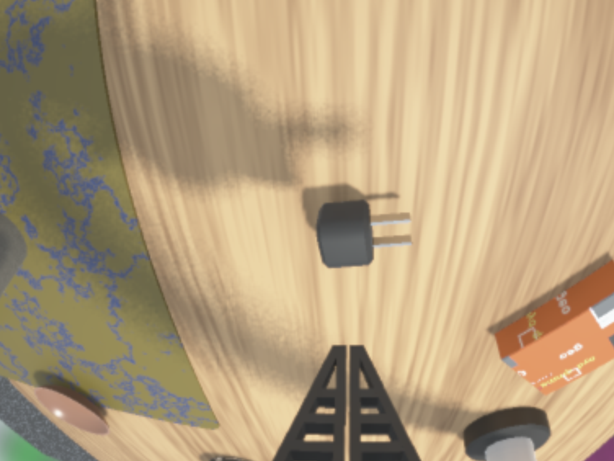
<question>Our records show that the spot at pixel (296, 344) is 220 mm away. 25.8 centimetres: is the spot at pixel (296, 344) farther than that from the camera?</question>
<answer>no</answer>
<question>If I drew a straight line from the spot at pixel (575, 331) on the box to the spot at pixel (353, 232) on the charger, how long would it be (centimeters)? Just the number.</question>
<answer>13.4</answer>
